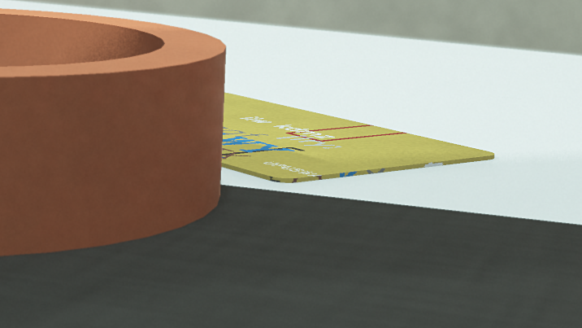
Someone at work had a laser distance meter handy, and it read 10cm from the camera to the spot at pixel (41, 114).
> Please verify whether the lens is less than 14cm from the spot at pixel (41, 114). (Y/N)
Y
